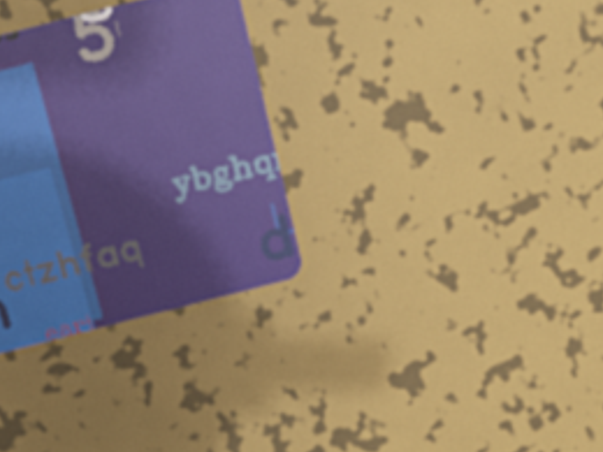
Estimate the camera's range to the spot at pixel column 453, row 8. About 0.217 meters.
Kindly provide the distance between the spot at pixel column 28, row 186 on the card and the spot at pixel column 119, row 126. About 0.019 meters.
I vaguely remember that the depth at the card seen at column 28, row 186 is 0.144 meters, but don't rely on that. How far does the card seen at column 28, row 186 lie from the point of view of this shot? About 0.212 meters.
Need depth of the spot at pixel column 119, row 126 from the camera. About 0.212 meters.
